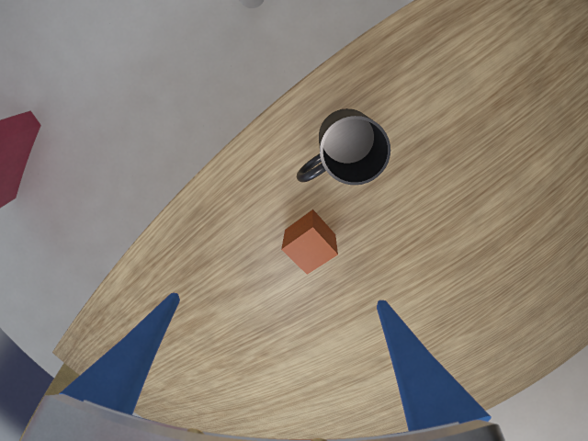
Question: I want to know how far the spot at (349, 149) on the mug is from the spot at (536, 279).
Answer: about 18.3 in

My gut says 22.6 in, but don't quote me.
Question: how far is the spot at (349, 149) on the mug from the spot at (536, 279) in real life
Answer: about 18.3 in

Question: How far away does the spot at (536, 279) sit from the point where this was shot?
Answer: about 16.8 in

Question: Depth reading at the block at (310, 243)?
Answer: about 14 in

